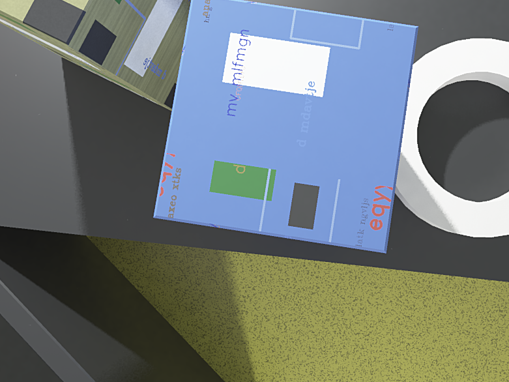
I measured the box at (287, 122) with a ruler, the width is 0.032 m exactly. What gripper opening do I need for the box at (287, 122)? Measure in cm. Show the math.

Physical size = 3.2 cm (your figure)
So the width is 3.2 cm.
